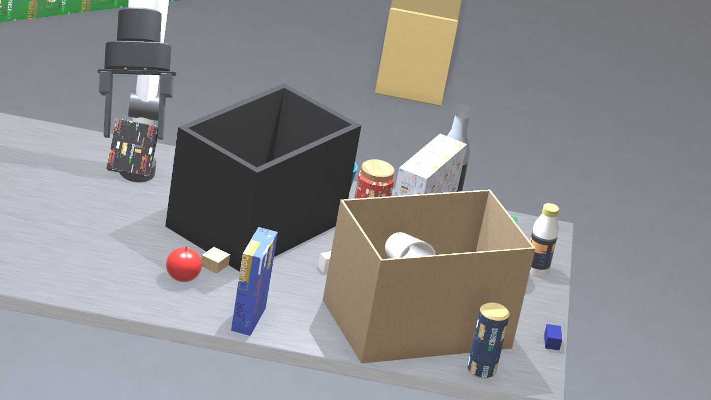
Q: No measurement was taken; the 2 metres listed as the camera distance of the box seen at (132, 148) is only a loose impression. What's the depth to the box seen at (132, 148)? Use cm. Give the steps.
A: Physical size ~ 7.4 cm
Edge pixels: (111, 143), (154, 152)
Size in pixels = sqrt((154 - 111)**2 + (152 - 143)**2) = 44 px
Focal length ~ 2160 px
Depth = focal length * physical size / size in pixels = 2160 * 7.4 / 44 = 363.3 cm
